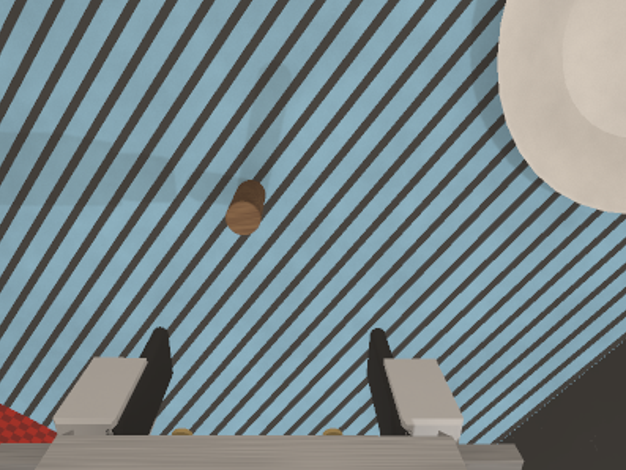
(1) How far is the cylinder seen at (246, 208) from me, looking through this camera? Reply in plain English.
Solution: It's 25 centimetres away.
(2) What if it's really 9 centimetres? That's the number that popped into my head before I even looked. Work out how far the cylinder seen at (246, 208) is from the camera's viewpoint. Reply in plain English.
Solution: 25 centimetres from the camera.
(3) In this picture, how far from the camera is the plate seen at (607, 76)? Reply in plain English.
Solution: About 28.6 centimetres from the camera.
